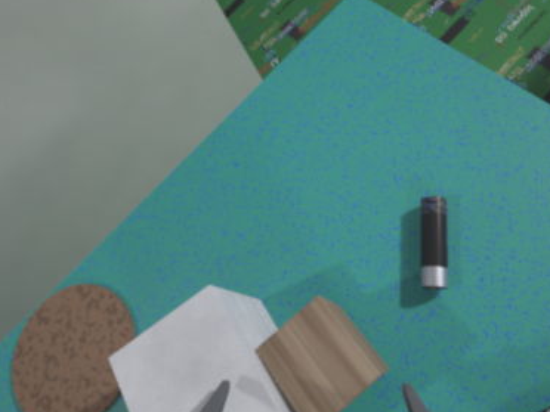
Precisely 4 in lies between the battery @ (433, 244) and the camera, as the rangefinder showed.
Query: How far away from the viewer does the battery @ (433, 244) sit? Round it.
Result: 4 in
